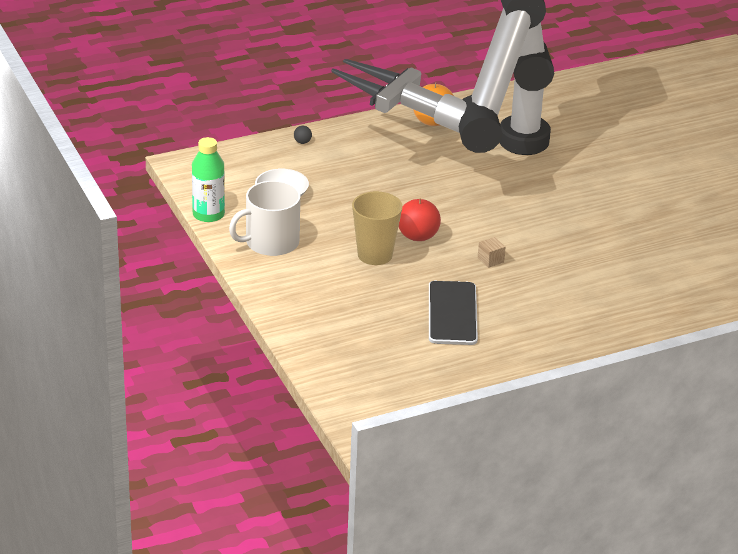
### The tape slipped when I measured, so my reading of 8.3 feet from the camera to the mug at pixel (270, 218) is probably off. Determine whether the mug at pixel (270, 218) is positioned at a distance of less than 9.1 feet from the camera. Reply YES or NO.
NO

